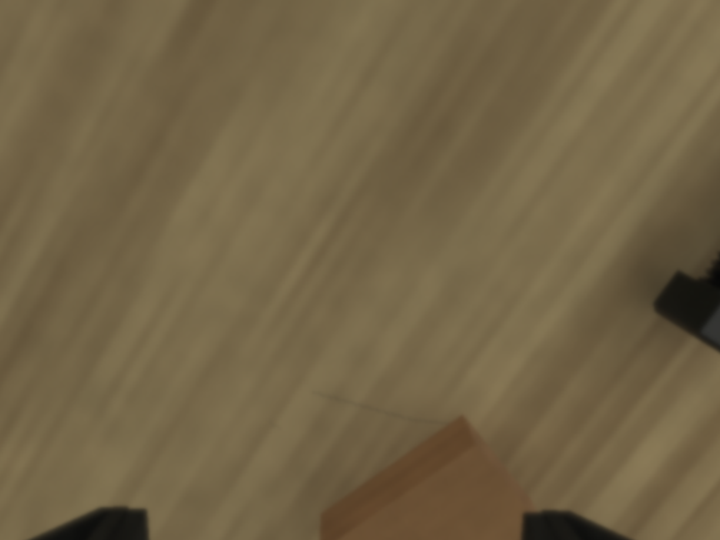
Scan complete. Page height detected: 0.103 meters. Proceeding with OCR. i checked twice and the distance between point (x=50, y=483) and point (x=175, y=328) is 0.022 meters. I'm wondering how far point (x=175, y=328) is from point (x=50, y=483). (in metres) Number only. 0.022
